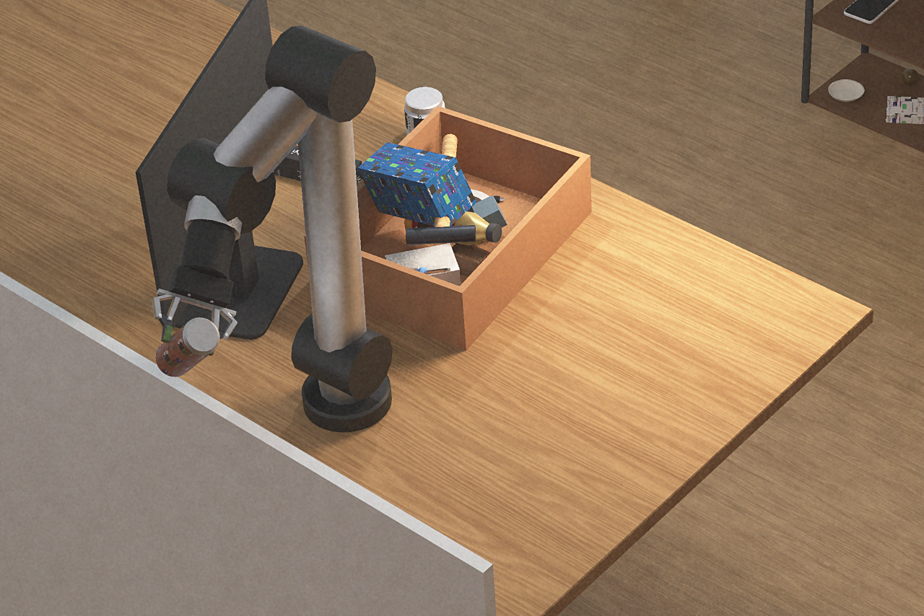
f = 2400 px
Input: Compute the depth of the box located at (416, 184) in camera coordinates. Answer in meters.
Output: It's roughly 3.83 m from the lens.
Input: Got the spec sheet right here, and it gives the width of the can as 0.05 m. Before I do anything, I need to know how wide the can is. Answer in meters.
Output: 0.05 m wide.
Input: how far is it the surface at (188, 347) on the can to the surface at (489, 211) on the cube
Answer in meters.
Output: Straight line: 0.82 m.
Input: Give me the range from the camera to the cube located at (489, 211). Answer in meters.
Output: That's 3.87 m.
